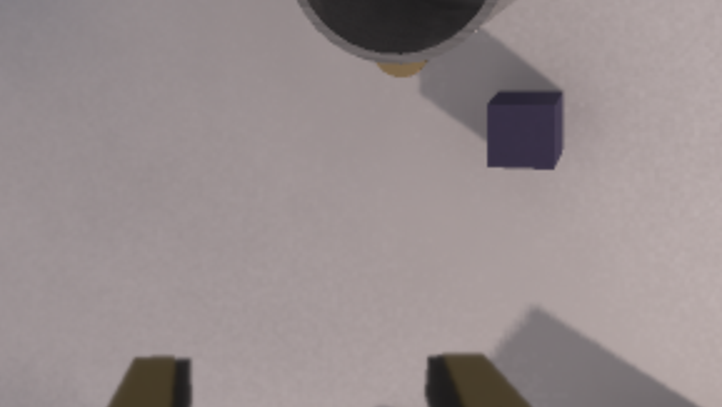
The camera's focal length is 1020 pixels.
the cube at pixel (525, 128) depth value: 37.8 cm
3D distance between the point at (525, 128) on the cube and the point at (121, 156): 18.8 cm
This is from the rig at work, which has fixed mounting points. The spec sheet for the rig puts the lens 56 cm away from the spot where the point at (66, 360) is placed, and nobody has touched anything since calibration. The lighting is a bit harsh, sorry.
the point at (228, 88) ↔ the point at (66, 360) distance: 19.4 cm
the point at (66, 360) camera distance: 56 cm
